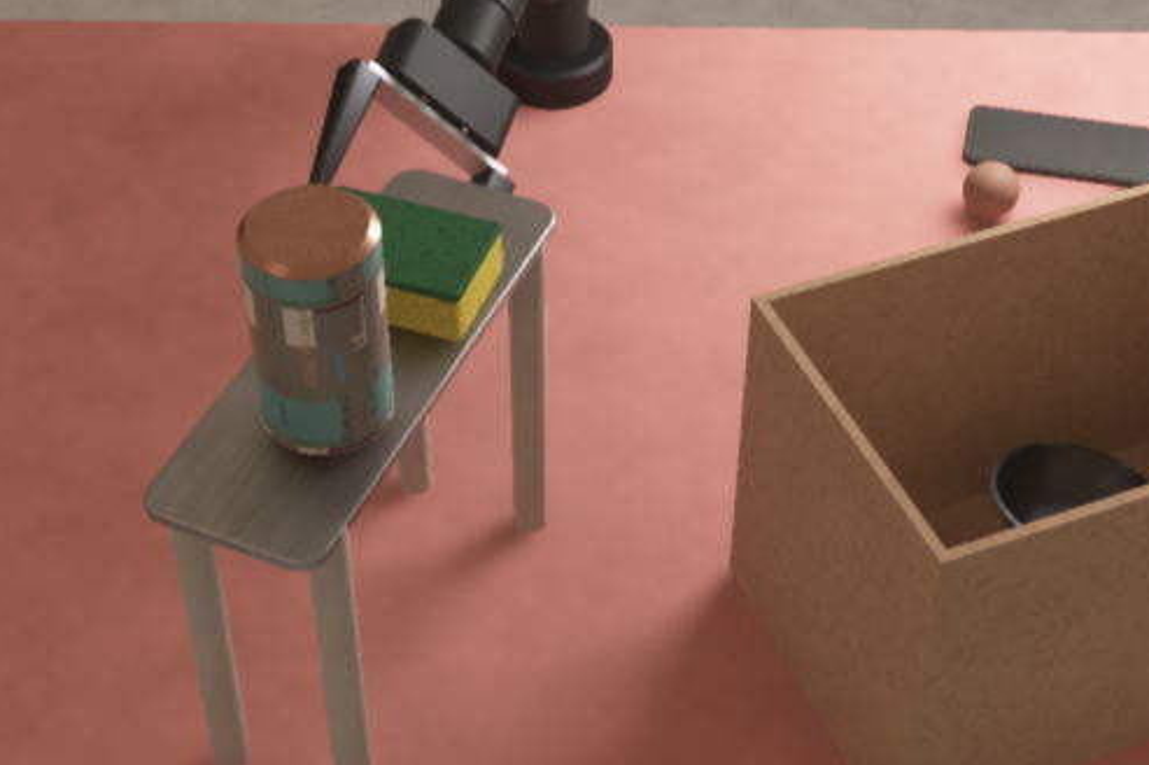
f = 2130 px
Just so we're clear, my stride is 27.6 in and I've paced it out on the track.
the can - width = 2.5 in
